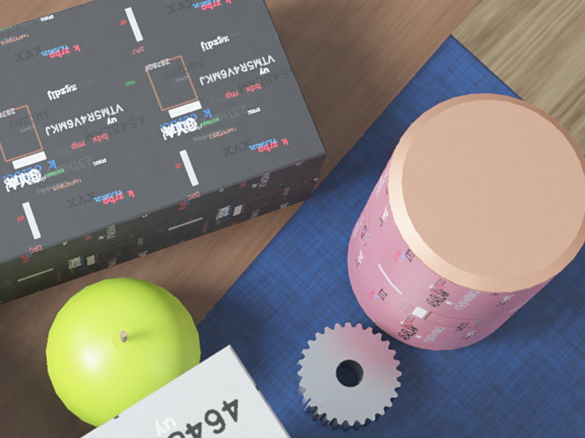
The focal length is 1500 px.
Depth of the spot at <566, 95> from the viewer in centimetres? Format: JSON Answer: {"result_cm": 143.8}
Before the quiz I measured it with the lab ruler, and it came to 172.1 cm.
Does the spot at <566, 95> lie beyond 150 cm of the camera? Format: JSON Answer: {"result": true}
